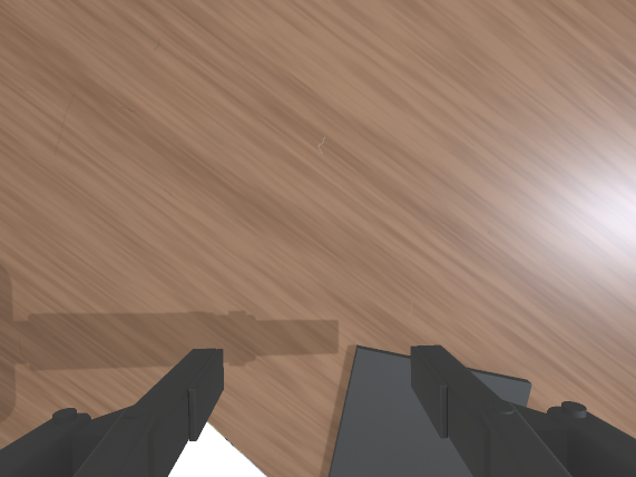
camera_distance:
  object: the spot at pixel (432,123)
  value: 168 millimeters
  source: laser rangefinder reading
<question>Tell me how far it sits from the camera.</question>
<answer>168 millimeters</answer>
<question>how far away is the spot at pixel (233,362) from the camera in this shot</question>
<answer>175 millimeters</answer>
